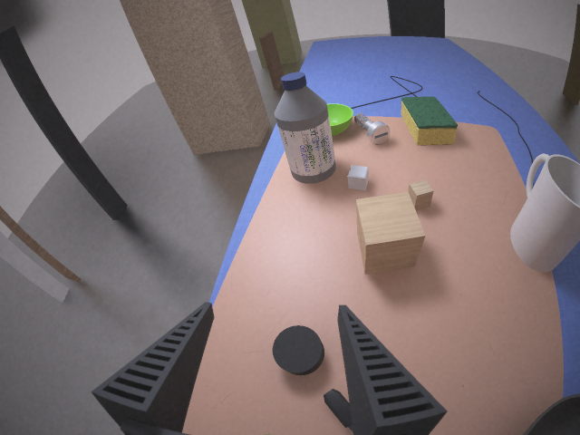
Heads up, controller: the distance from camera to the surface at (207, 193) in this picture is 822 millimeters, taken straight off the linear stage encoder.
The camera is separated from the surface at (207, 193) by 822 millimeters.
